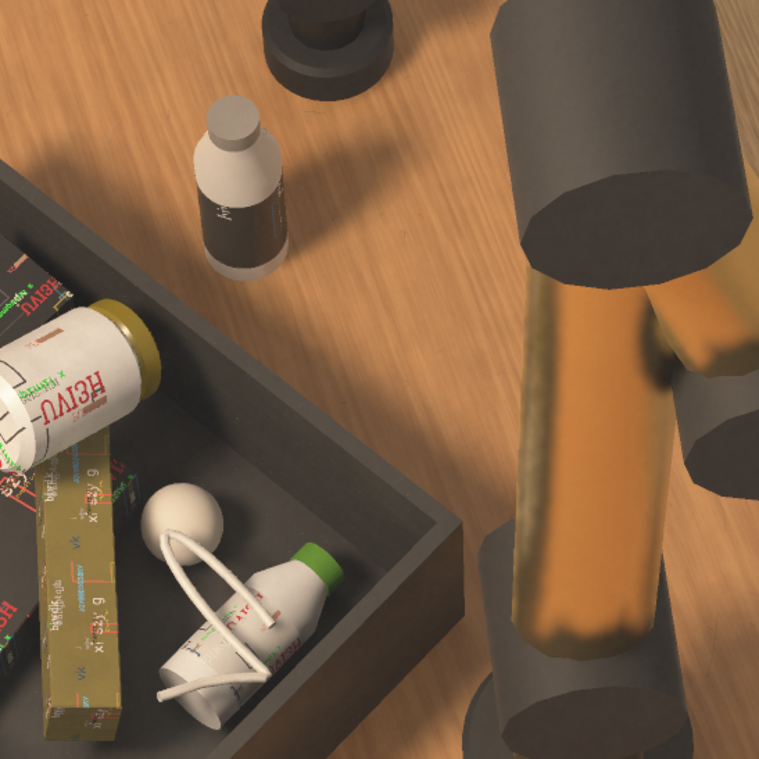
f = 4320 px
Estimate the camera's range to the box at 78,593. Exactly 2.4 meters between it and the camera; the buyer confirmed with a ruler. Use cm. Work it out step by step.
Depth ≈ 240.0 cm, as given
There's nothing to calculate: the depth is 240.0 cm.
